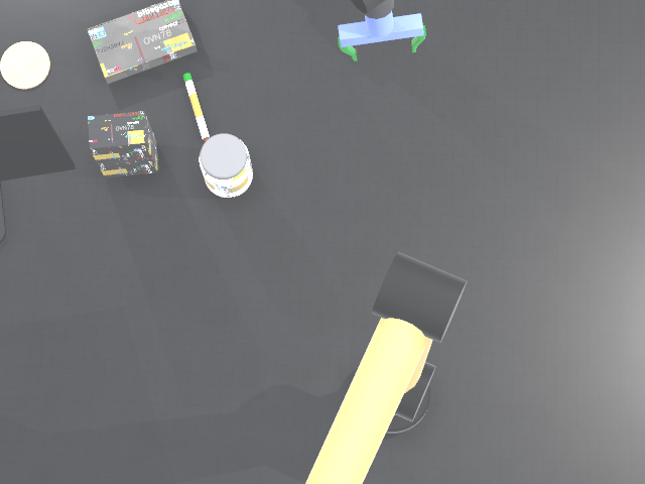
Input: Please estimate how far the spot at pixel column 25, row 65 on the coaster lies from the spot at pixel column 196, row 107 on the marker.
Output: about 1.1 ft
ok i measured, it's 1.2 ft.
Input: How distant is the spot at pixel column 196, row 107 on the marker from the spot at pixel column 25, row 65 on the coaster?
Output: 1.2 ft
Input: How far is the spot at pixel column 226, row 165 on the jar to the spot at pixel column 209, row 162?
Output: about 0.1 ft
